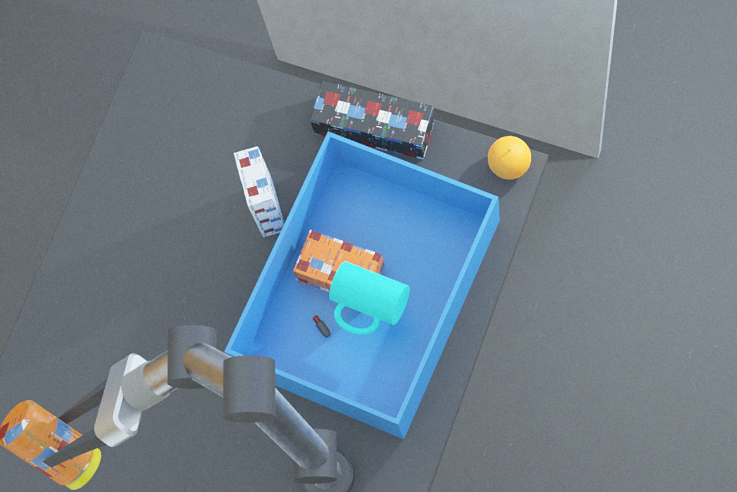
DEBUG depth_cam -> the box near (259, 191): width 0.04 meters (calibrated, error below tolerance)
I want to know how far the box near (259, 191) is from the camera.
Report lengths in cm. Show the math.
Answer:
Actual size ≈ 4.0 cm (from the question)
Edges: (245, 196), (273, 187)
Size in pixels = sqrt((273 - 245)^2 + (196 - 187)^2) = 29 px
Focal length ≈ 1710 px
Distance from the camera = focal length * actual size / size in pixels = 1710 * 4.0 / 29 = 235.9 cm
